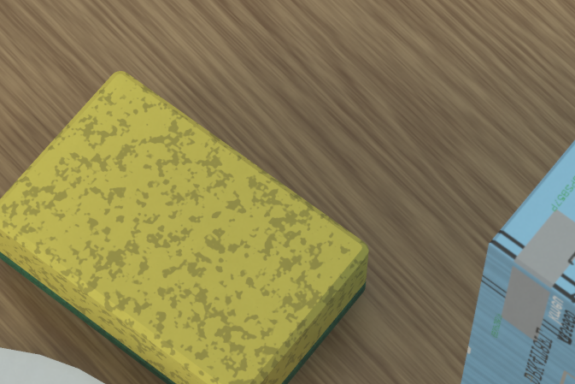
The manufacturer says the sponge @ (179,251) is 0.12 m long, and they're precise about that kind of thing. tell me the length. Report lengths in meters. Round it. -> 0.12 m
